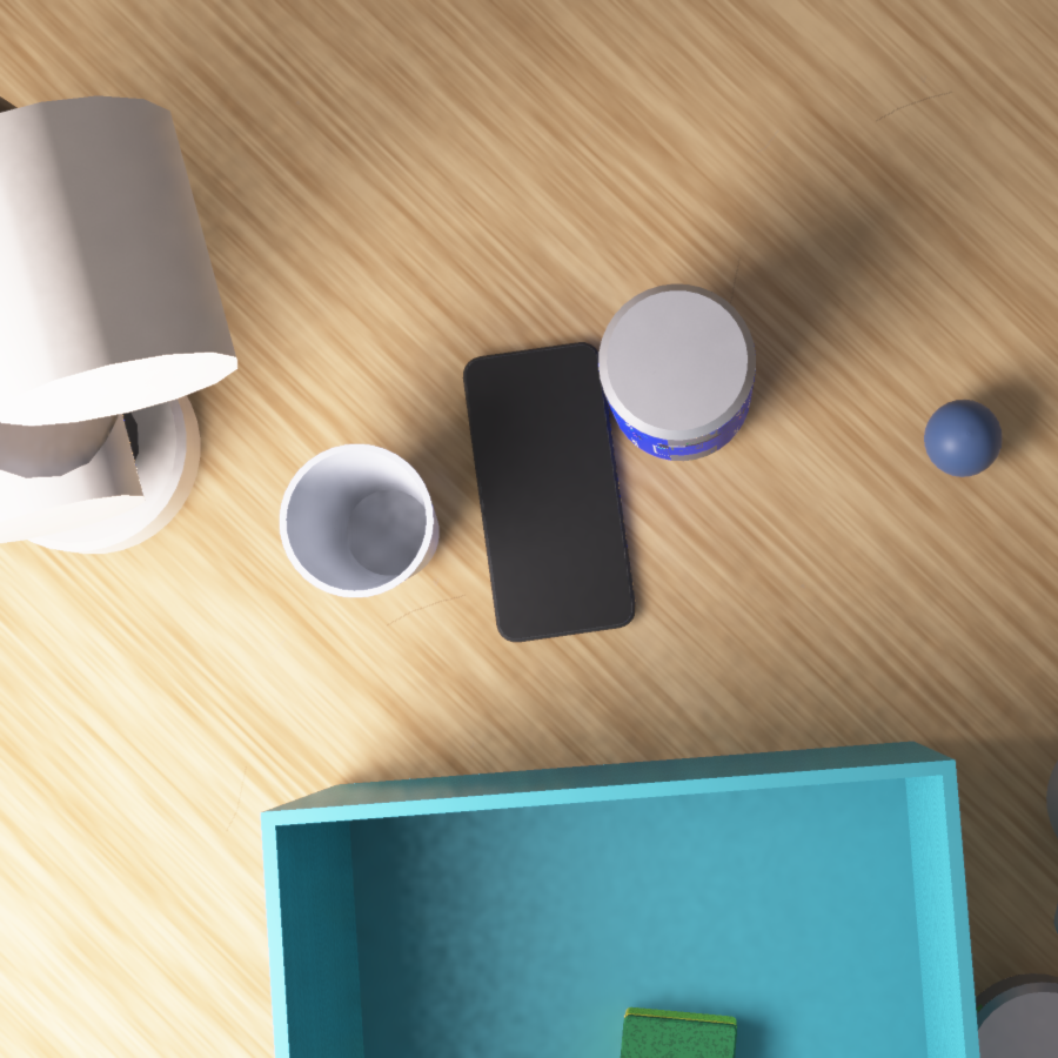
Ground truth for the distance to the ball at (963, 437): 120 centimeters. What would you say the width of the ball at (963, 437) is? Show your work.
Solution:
Depth ≈ 120.0 cm (from the question)
Edges: (935, 465), (990, 410)
Size in pixels = √((990 − 935)² + (465 − 410)²) = 78 px
Focal length ≈ 1930 px
True size = depth × size in pixels ÷ focal length = 120.0 × 78 ÷ 1930 = 4.8 cm
